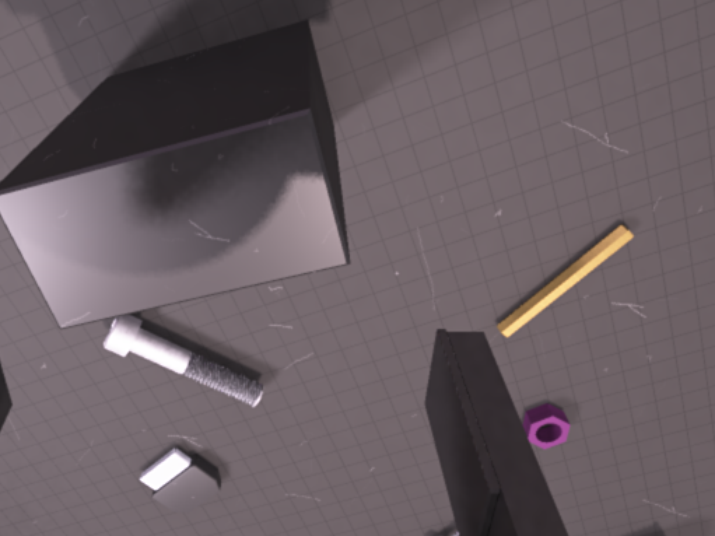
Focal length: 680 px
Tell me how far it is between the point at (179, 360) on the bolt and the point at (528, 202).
The segment joining the point at (179, 360) on the bolt and the point at (528, 202) has a length of 143 mm.
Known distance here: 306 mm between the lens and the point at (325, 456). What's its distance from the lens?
The distance between the lens and the point at (325, 456) is 306 mm.
